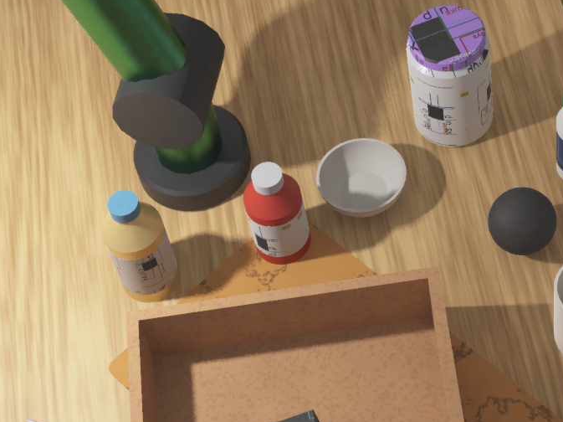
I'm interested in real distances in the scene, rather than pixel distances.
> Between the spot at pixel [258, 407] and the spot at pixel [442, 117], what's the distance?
~0.35 meters
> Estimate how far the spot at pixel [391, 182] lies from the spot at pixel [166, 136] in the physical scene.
~0.24 meters
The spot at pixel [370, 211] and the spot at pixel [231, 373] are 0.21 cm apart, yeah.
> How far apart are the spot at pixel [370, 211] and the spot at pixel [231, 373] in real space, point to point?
About 0.21 meters, going by the photo. Is 0.21 cm a typo?
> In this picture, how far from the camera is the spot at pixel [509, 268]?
~1.67 meters
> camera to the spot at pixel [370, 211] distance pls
~1.69 meters
